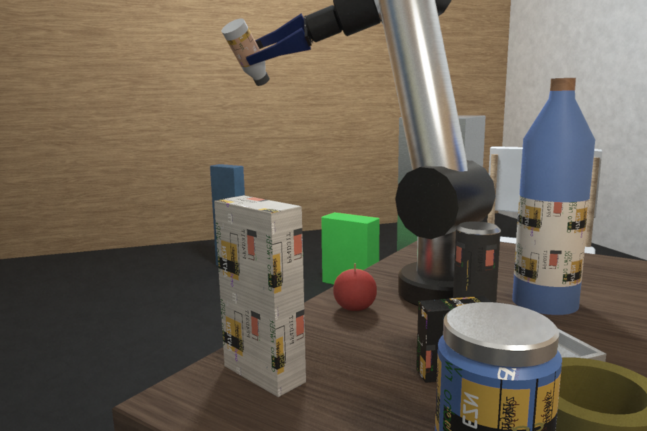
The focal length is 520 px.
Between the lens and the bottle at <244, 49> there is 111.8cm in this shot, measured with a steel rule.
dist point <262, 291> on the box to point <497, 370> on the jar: 29.4cm.
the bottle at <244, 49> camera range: 111.8cm.
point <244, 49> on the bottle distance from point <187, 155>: 359.3cm.
